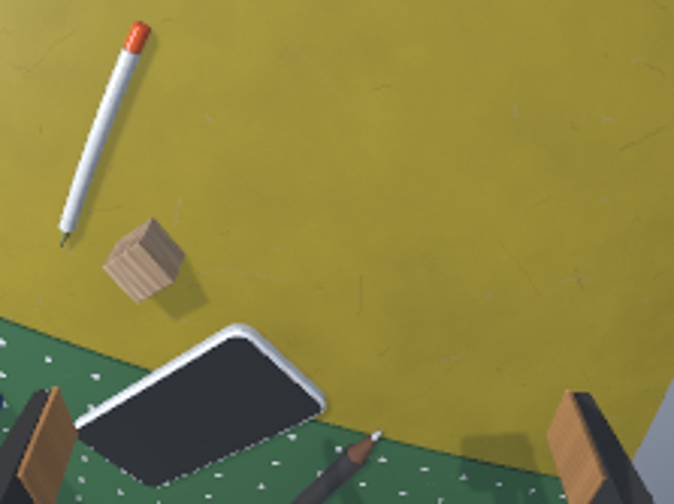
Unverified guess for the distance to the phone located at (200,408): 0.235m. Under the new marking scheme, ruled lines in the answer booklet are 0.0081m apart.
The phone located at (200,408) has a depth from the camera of 0.284m.
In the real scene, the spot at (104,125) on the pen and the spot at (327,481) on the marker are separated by 0.23m, point to point.
